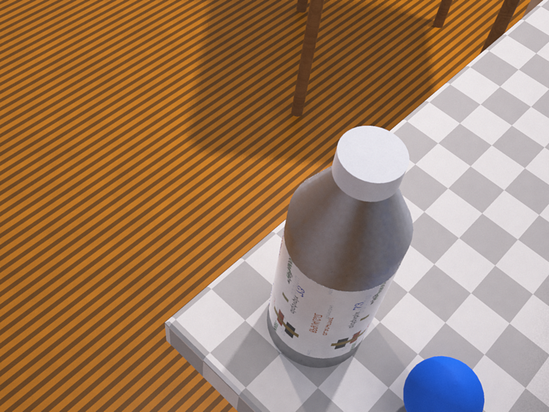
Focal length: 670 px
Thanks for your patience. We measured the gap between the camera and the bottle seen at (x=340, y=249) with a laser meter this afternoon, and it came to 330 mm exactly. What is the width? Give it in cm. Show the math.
Depth ≈ 33.0 cm (your figure)
Endpoints: (286, 218), (395, 273)
Apparent size = √((395 - 286)² + (273 - 218)²) = 122 px
True size = depth · apparent size / focal length = 33.0 · 122 / 670 = 6.0 cm
